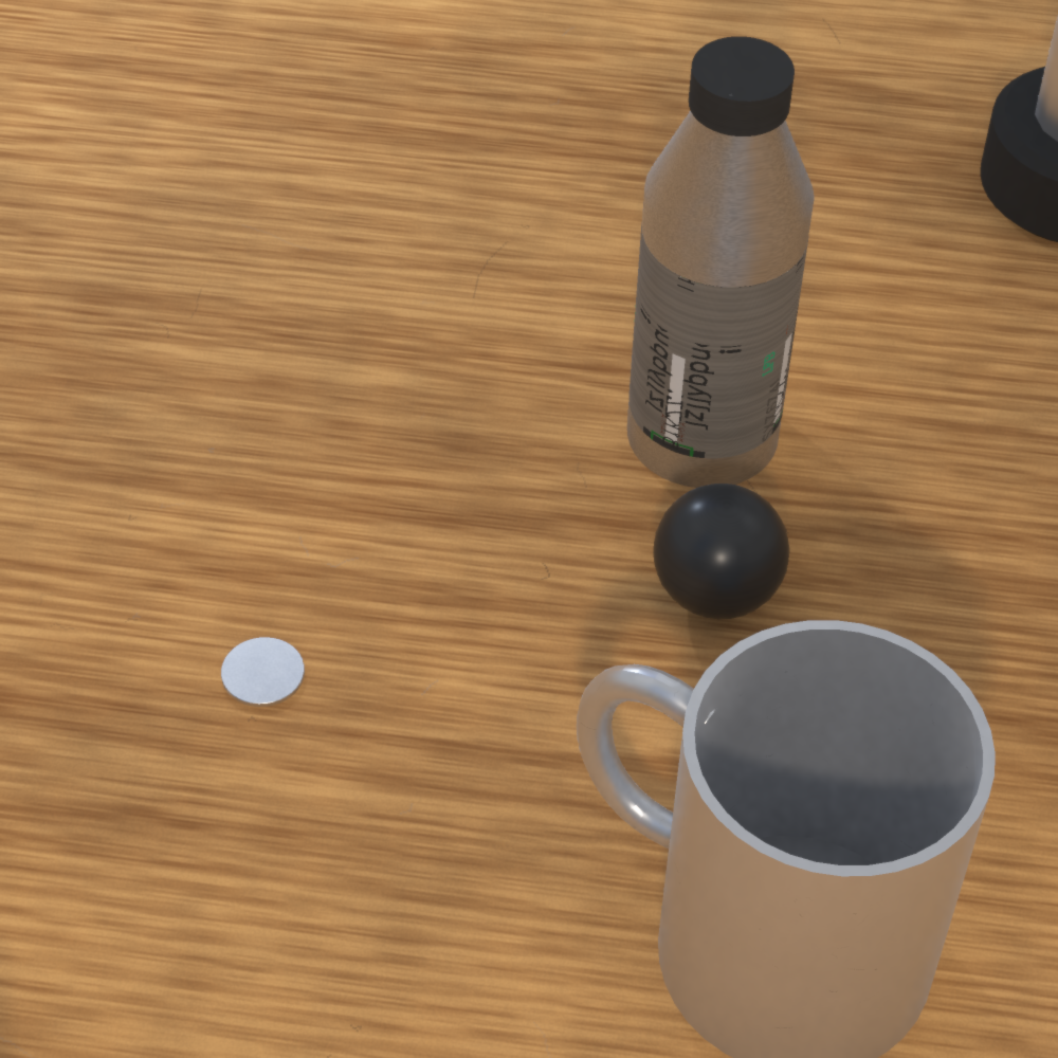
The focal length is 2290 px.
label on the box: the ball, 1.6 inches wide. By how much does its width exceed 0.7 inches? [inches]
0.9 inches
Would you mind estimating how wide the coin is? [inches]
1 inch
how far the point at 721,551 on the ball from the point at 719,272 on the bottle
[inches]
3.3 inches
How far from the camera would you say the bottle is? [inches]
26.6 inches
